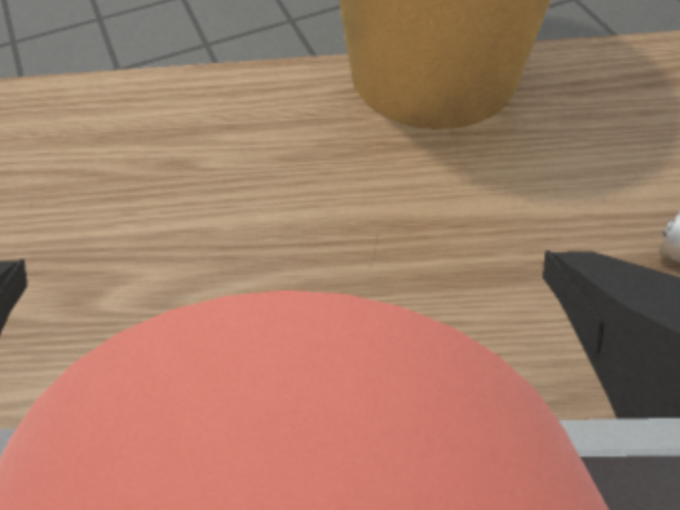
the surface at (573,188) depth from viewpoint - 23 cm
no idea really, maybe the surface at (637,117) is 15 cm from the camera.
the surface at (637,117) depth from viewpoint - 25 cm
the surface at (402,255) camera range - 22 cm
